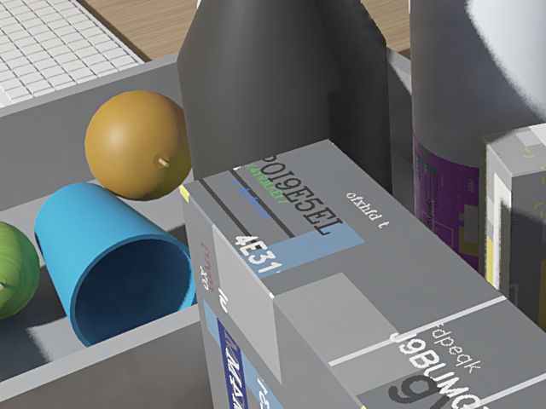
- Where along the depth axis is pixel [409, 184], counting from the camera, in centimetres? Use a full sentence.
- The range from the camera to pixel [409, 184] is 82.5 cm.
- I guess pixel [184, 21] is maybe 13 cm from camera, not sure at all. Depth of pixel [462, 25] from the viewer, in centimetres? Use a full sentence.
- The camera sees pixel [462, 25] at a depth of 51.2 cm.
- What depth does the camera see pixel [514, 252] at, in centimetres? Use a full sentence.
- The camera sees pixel [514, 252] at a depth of 50.6 cm.
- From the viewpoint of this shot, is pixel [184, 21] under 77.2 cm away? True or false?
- false
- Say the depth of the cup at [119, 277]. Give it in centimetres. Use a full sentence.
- In camera coordinates, the cup at [119, 277] has a depth of 73.9 cm.
